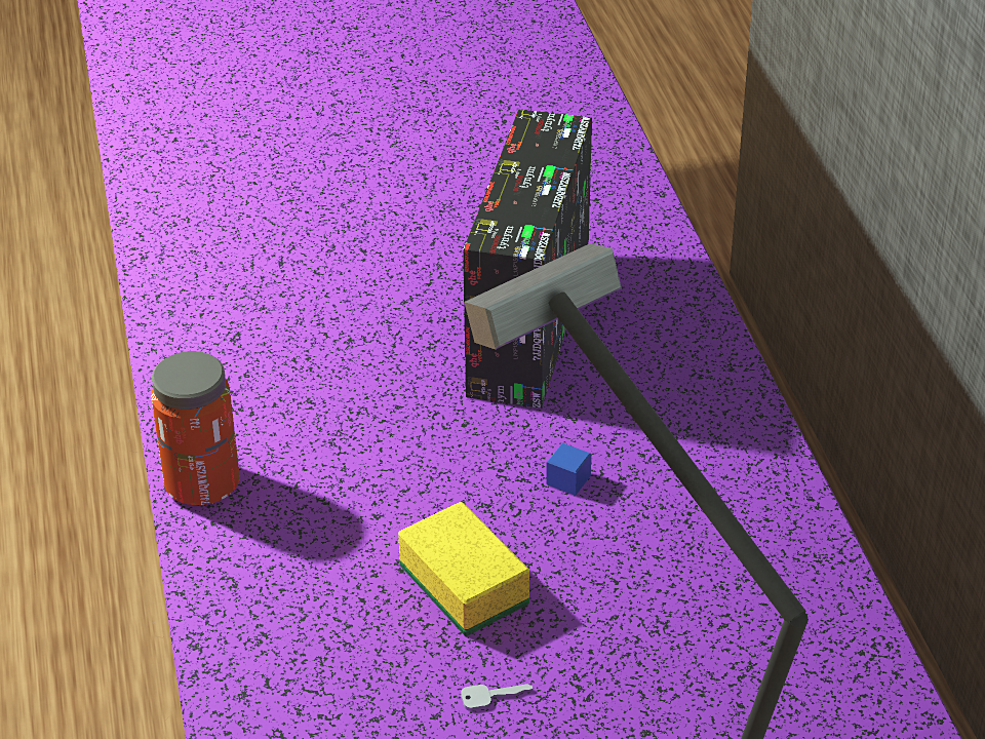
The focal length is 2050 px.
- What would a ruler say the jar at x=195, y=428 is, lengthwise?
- 12cm
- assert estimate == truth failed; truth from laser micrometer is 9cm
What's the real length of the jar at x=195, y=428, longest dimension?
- 9cm
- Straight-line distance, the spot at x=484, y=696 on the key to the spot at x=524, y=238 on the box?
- 27cm
